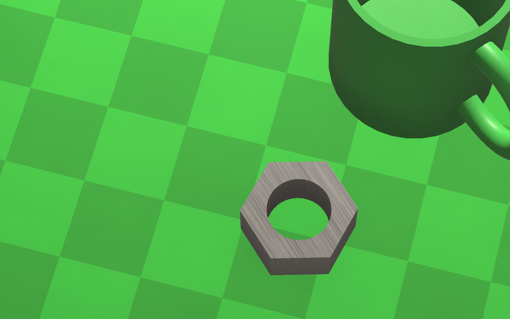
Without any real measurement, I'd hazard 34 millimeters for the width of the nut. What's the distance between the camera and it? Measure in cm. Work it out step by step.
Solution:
True size ~ 4.4 cm
Edges: (240, 219), (356, 217)
Apparent size = sqrt((356 - 240)**2 + (219 - 217)**2) = 116 px
Focal length ~ 1730 px
Distance = focal length * true size / apparent size = 1730 * 4.4 / 116 = 65.6 cm
